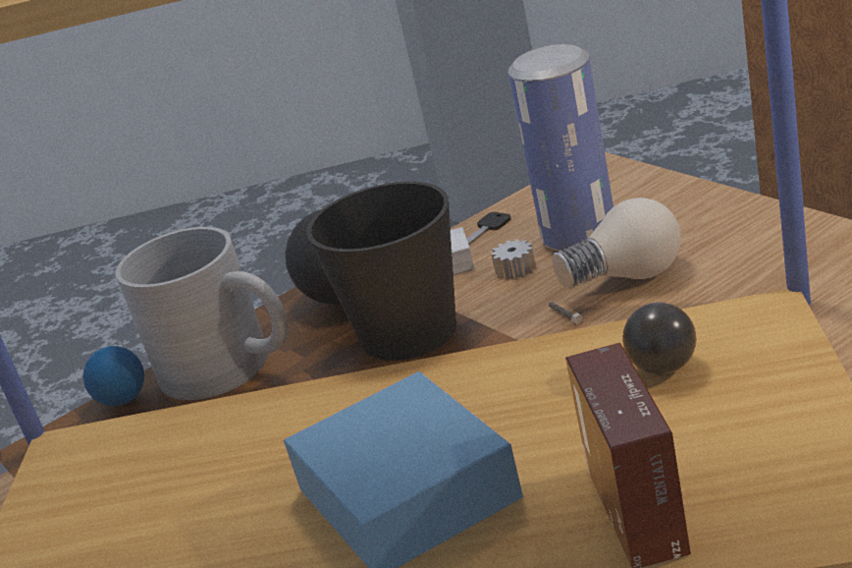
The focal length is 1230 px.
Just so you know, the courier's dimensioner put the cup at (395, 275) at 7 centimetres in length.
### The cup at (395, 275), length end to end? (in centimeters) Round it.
7 centimetres

